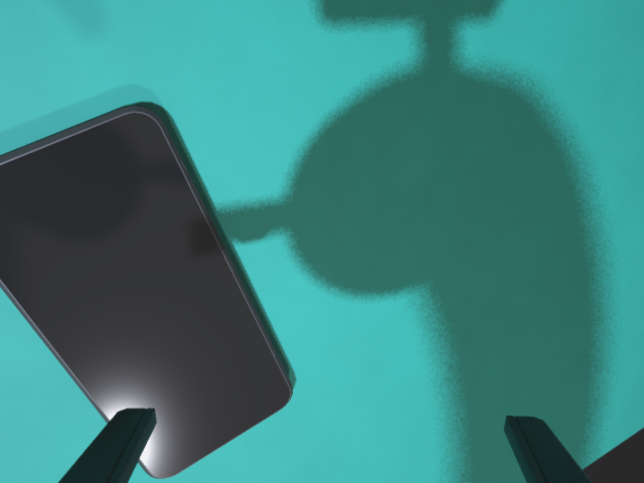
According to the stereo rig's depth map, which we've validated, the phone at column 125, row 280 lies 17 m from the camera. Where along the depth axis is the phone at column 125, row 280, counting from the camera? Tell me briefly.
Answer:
17 m can't be right. It looks like about 17.2cm.
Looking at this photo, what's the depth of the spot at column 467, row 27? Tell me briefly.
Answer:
Roughly 20.7cm.
